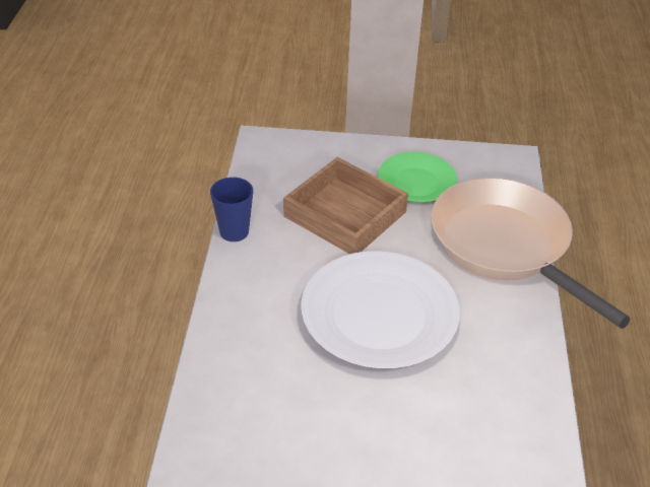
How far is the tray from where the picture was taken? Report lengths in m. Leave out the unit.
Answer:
1.62
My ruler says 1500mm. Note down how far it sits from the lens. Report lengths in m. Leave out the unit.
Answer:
1.5
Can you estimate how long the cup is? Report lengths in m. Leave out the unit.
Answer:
0.1
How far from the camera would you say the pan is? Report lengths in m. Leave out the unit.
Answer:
1.45
